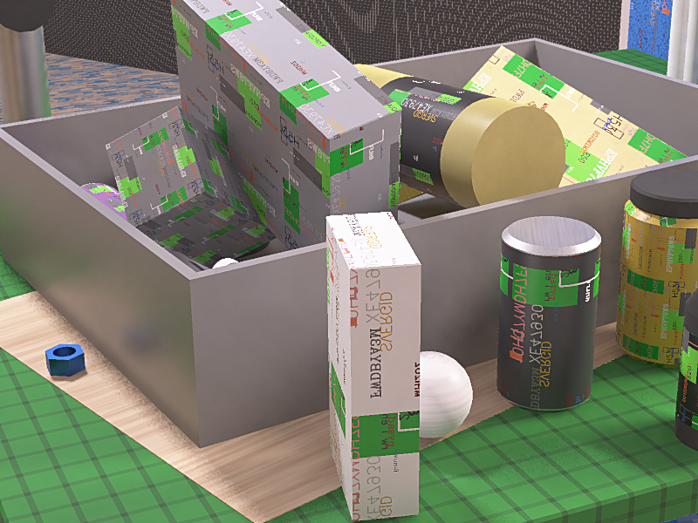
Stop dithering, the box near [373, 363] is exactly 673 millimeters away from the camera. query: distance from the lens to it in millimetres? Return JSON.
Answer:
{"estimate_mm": 673}
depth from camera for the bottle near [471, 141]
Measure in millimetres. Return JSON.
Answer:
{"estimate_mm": 866}
